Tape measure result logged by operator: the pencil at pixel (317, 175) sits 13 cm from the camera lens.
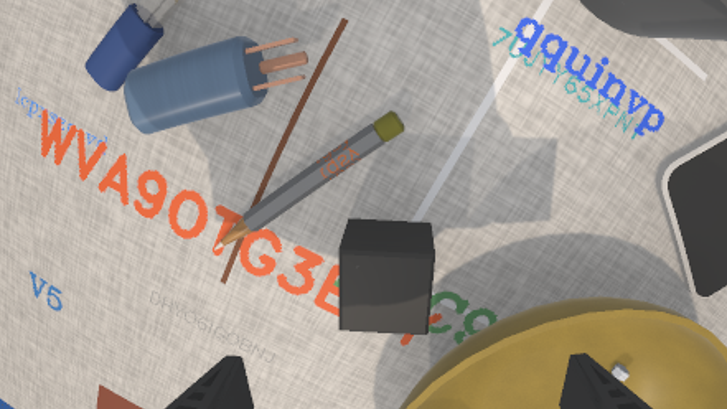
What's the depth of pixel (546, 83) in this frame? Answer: 12.2 cm.
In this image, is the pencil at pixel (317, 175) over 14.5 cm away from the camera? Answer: No.
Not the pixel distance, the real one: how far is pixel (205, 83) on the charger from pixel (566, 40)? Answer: 9.5 cm.
